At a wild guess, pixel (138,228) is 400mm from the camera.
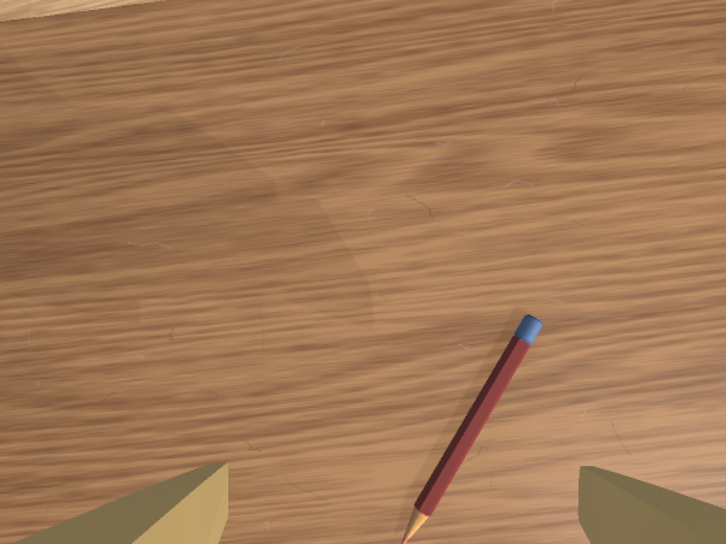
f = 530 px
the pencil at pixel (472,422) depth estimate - 206mm
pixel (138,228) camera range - 222mm
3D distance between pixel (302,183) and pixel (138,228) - 72mm
